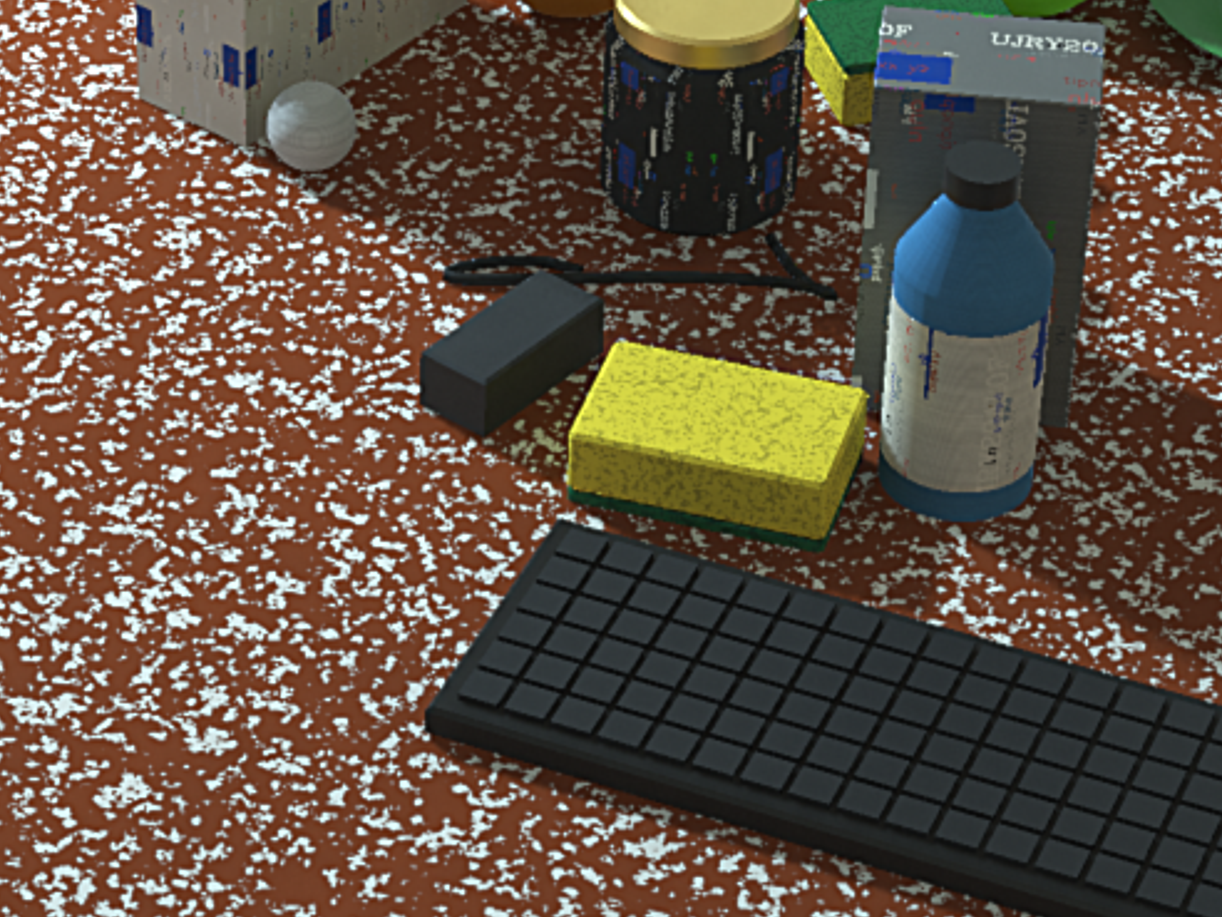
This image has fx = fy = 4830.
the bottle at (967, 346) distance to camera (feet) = 6
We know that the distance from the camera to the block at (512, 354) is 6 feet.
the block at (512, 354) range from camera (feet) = 6
